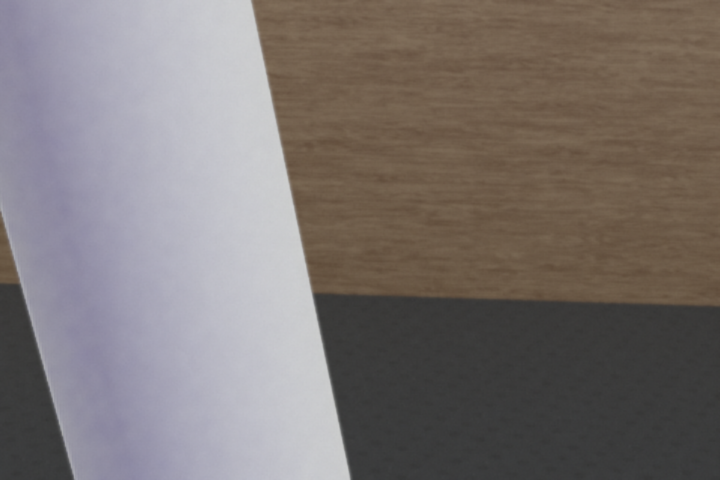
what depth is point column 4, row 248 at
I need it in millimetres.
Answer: Approx. 3663 millimeters.
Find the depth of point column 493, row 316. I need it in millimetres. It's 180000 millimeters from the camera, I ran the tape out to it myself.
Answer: About 3496 millimeters, going by the photo. Is 180000 millimeters a typo?
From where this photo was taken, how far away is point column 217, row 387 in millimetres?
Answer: Approx. 416 millimeters.
